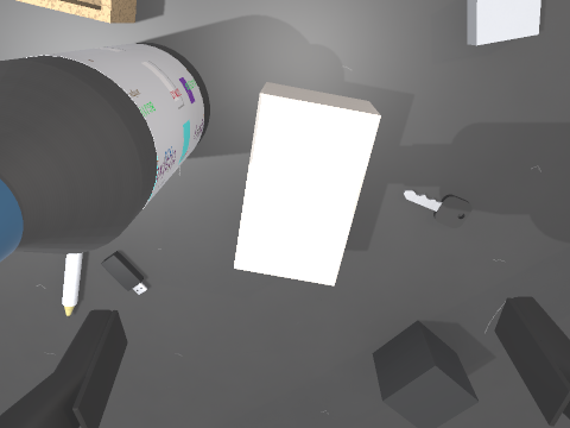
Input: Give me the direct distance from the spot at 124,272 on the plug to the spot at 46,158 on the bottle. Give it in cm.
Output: 17.7
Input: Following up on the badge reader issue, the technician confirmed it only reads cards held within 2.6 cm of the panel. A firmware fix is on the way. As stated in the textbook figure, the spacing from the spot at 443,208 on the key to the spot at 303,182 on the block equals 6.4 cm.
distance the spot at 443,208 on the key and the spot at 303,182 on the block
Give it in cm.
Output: 6.4
